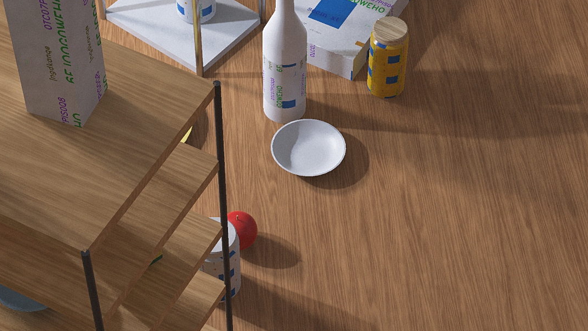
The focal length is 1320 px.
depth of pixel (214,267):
2.02 m
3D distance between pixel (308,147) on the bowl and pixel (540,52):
0.5 m
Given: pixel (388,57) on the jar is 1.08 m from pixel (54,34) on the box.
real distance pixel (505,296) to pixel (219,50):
0.74 m
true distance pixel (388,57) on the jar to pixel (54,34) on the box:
1.08 m
